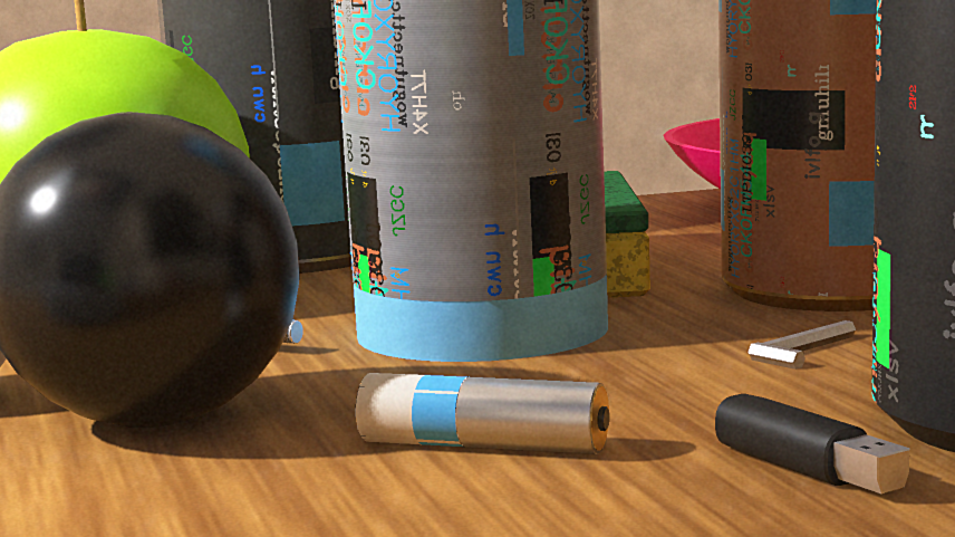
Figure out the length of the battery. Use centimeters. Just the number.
5.2
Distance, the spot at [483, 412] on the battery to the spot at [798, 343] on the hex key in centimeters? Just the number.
10.6
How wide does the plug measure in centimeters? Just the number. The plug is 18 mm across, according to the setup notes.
1.8
